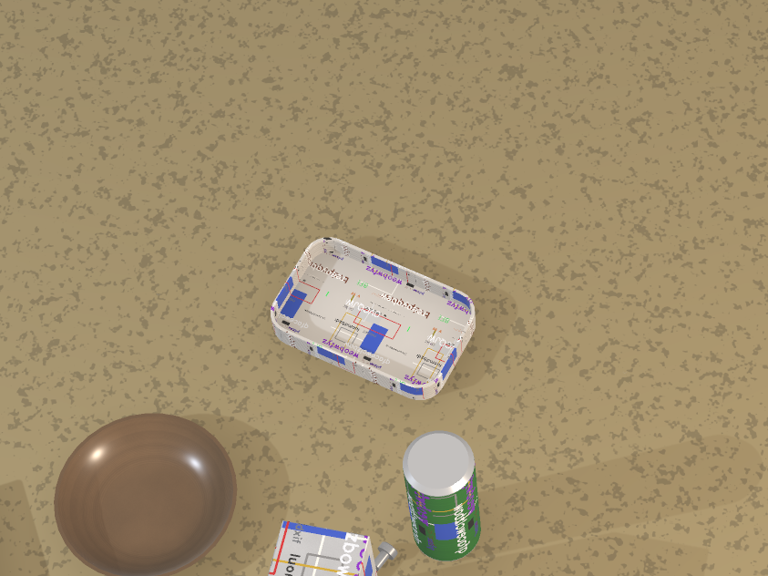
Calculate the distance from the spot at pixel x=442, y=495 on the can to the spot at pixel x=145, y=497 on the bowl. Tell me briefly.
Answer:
It comes to 0.28m.
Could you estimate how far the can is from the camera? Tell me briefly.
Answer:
It's roughly 1.75m from the lens.
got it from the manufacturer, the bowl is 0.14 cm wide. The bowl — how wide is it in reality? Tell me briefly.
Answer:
That 0.14 cm doesn't fit this picture. I'd estimate 0.14m.
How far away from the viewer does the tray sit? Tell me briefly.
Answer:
Close to 1.96m.
